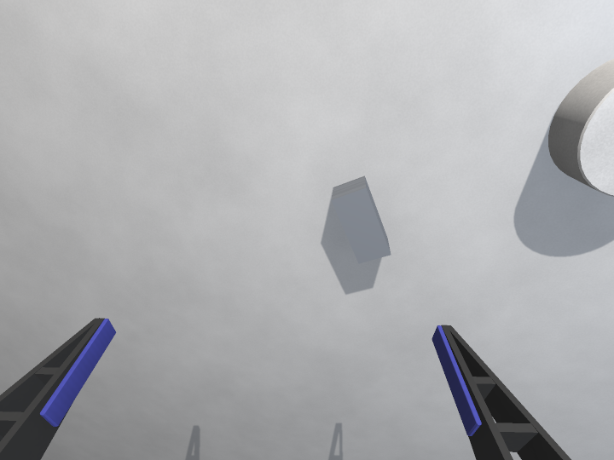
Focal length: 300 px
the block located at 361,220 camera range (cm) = 14.6
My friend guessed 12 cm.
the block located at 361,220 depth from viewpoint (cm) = 14.6
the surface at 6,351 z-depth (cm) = 27.7
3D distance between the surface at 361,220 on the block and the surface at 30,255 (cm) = 23.3
